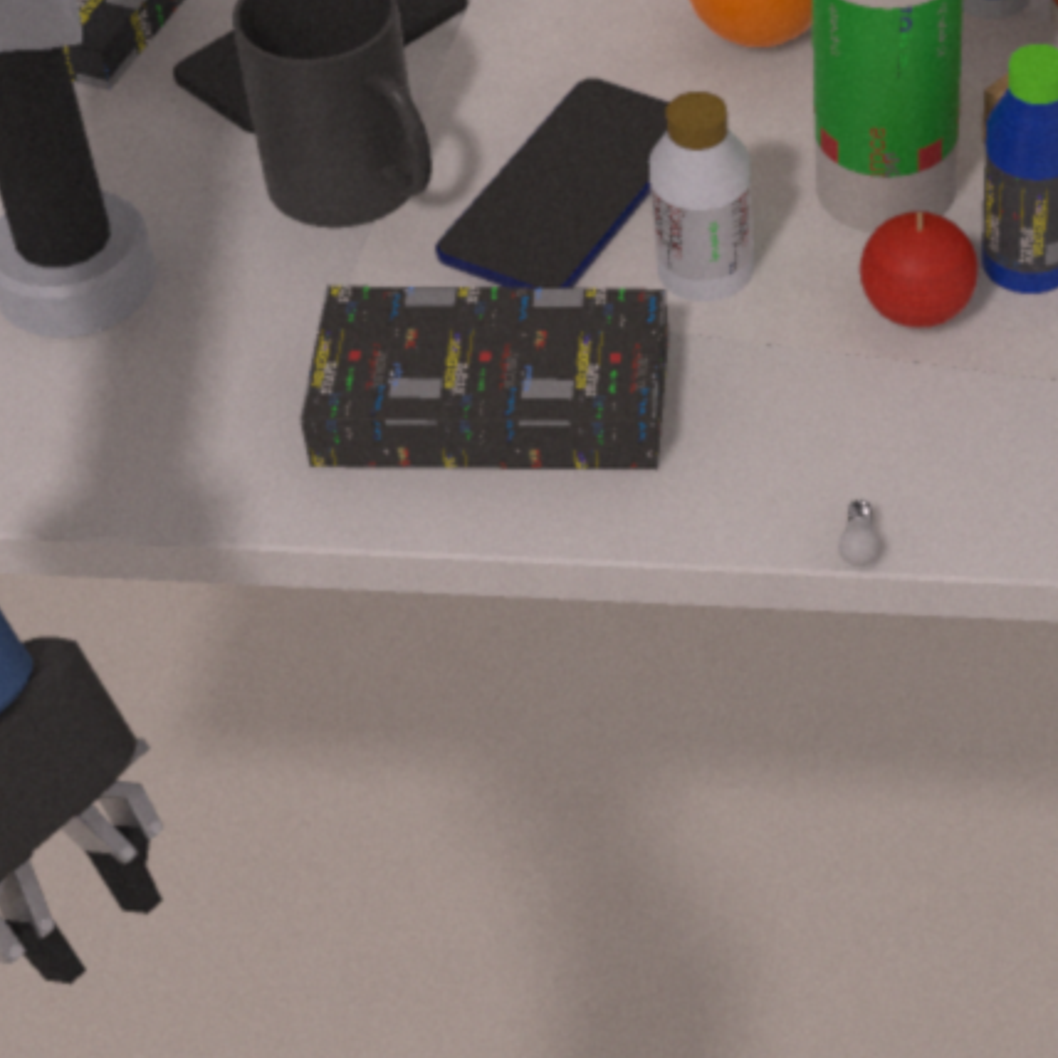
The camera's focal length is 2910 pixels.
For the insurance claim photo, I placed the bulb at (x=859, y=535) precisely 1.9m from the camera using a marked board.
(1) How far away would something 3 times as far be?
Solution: 5.7m
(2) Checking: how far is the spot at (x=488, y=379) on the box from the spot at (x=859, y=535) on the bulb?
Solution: 0.28m
